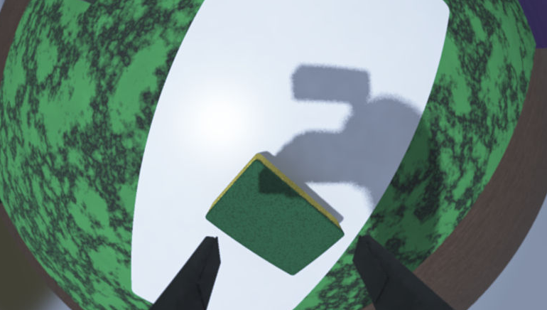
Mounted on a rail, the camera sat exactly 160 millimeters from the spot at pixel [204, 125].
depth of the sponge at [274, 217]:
152 millimeters
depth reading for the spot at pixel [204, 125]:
160 millimeters
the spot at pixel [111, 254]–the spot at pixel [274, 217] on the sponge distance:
257 millimeters
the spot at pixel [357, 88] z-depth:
155 millimeters
